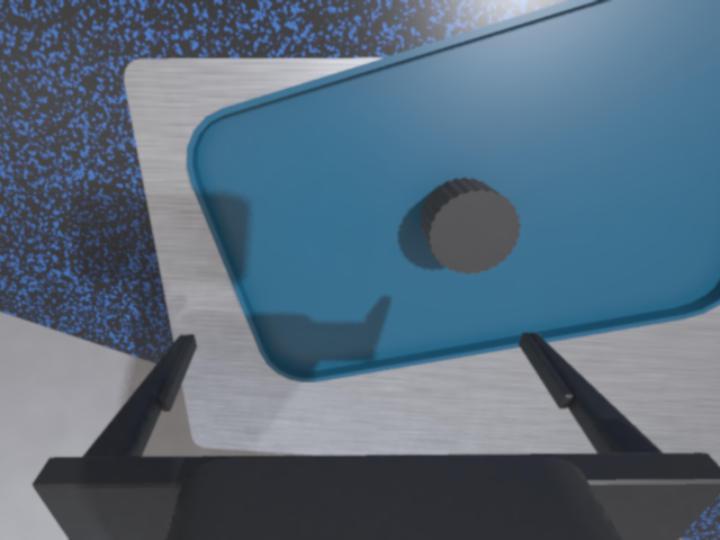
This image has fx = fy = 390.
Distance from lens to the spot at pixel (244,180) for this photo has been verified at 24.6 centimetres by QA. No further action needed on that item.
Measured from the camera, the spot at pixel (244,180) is 24.6 centimetres away.
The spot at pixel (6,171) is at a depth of 24.5 centimetres.
